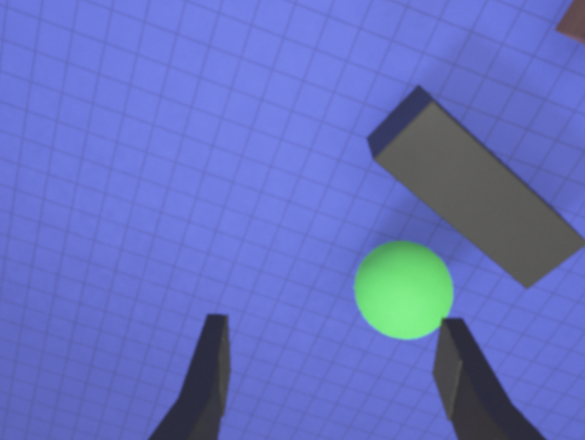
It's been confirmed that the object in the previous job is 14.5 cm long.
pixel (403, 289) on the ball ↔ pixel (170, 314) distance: 11.9 cm.
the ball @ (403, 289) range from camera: 19 cm.
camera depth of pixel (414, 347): 25.1 cm.
